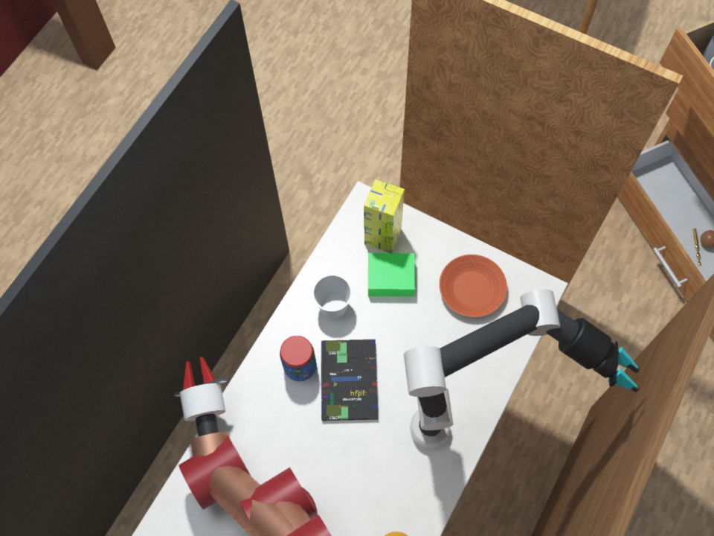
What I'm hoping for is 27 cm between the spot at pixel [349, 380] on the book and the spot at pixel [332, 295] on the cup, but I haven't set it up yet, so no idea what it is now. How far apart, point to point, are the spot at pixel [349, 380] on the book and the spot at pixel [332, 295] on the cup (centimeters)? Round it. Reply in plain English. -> 20 cm or so.
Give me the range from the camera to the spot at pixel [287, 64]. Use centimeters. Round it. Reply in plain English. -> Looks like 303 cm.
